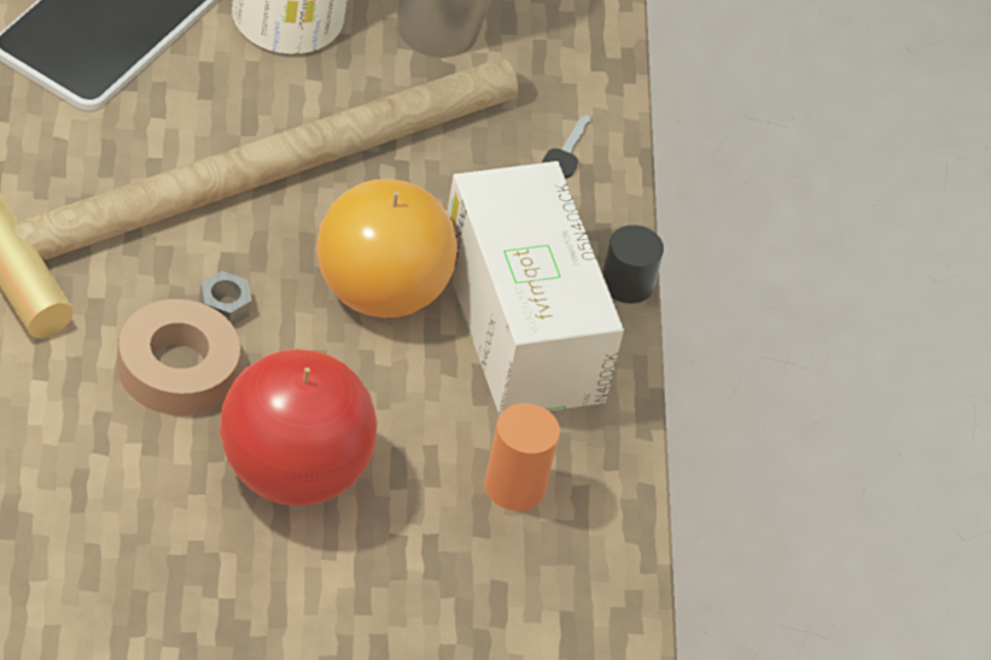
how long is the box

0.14 metres, roughly.

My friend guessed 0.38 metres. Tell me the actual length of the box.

0.14 metres.

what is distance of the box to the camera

Approximately 2 metres.

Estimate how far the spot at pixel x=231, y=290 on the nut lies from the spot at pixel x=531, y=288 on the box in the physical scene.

Approximately 0.17 metres.

